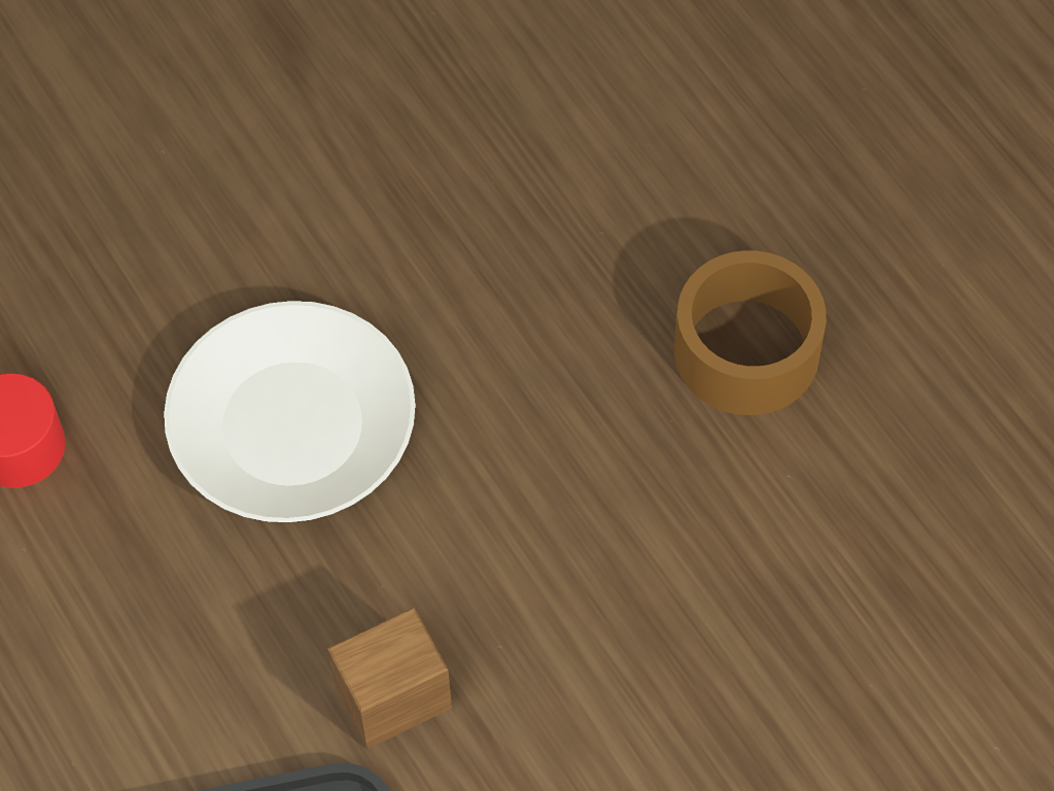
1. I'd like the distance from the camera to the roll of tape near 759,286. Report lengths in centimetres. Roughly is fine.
166 cm
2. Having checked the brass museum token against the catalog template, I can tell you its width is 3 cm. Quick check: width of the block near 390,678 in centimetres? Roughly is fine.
6 cm
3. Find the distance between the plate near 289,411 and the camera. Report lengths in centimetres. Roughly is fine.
164 cm
